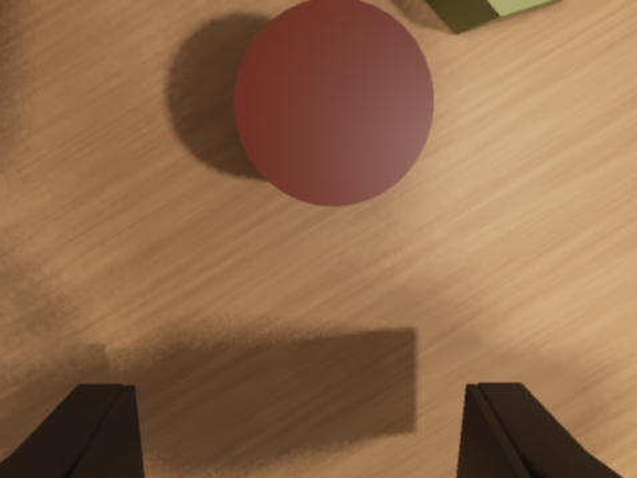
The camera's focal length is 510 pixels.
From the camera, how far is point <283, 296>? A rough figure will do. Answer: 0.1 meters or so.
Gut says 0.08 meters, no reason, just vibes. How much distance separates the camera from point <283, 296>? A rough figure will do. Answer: Estimated at 0.1 meters.
